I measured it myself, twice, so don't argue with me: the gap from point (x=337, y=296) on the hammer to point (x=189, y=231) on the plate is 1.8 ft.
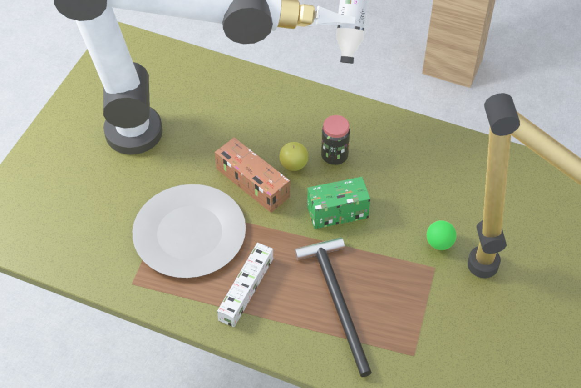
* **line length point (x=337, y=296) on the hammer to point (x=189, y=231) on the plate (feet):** 1.8
